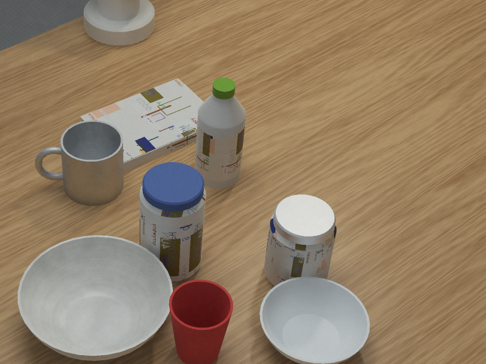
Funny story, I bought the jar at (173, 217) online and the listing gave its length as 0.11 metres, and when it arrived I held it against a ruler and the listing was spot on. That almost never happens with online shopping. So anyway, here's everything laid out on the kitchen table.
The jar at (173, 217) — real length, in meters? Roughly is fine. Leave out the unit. 0.11
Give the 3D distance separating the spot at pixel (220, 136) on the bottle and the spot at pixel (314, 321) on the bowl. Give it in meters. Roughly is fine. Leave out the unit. 0.2
